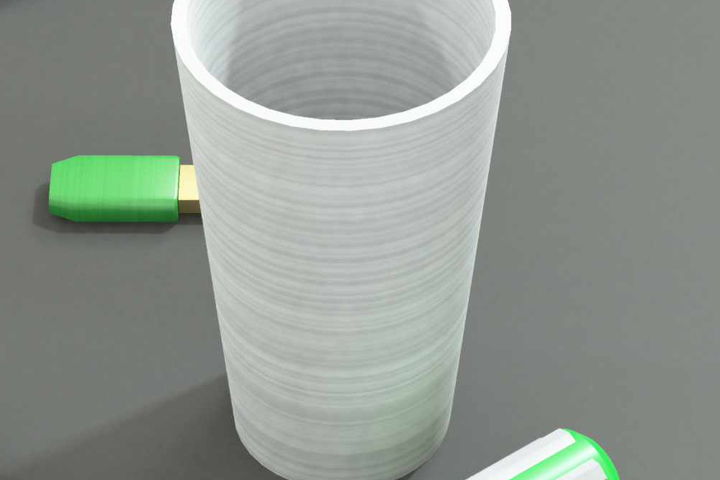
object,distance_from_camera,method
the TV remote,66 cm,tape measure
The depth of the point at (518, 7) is 95.1 cm.
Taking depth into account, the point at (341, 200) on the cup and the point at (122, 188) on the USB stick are 13.8 cm apart.
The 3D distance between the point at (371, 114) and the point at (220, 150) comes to 6.5 cm.
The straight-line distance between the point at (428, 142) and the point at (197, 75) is 4.7 cm.
